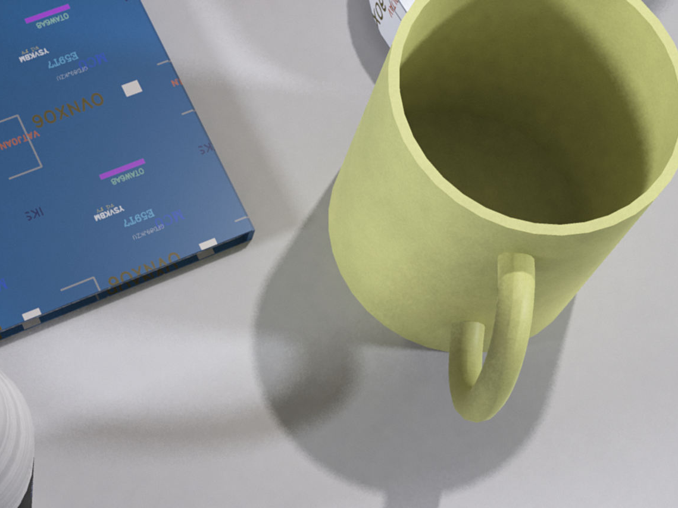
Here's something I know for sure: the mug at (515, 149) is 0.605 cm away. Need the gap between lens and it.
0.605 cm can't be right. It looks like about 0.605 m.
